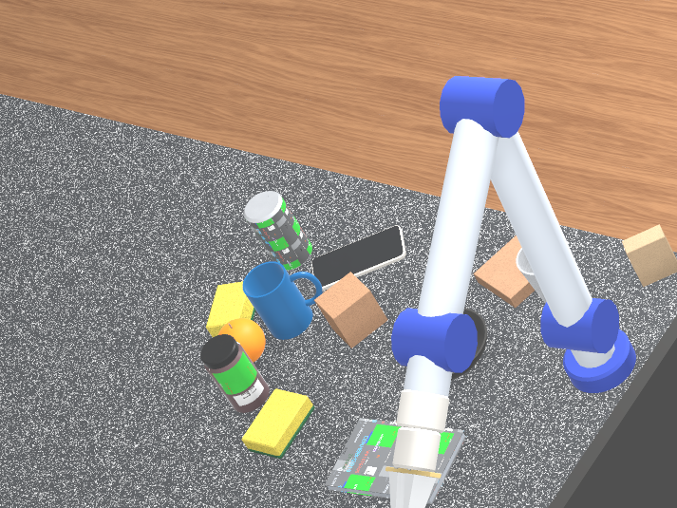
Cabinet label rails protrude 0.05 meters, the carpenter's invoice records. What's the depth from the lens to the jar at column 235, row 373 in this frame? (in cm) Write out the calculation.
True size ≈ 13.0 cm
Opposite edges: (211, 339), (259, 408)
Size in pixels = √((259 − 211)² + (408 − 339)²) = 84 px
Focal length ≈ 2770 px
Distance from the camera = focal length × true size / size in pixels = 2770 × 13.0 / 84 = 428.7 cm
